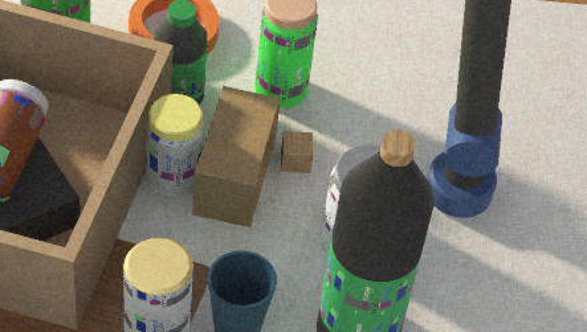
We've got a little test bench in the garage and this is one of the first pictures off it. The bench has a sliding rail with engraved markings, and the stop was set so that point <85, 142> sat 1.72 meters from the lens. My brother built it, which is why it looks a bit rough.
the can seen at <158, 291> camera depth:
1.47 meters
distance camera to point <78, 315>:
1.57 meters
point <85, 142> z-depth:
1.72 meters
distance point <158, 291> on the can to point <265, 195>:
0.27 meters
